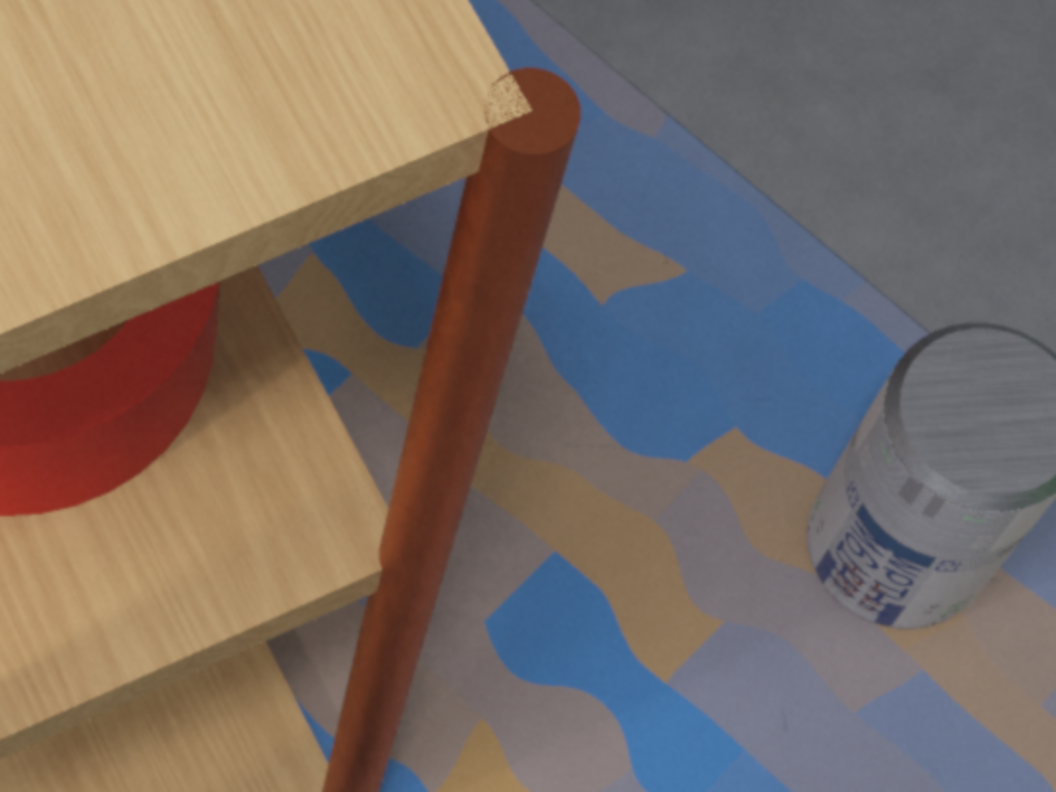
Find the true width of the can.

Around 2.6 in

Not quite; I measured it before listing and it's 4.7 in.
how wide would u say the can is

4.7 in

